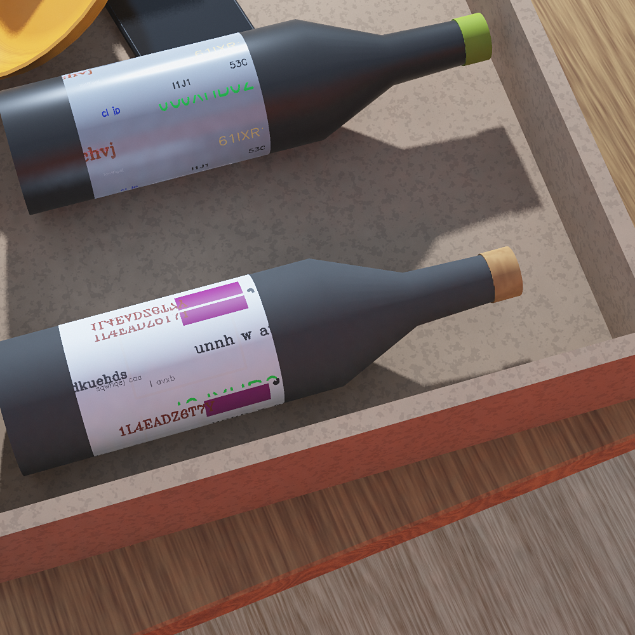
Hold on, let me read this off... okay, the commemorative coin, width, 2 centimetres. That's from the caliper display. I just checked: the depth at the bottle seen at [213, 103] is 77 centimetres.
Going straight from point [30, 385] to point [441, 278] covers 21 centimetres.
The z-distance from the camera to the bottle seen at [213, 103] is 77 centimetres.
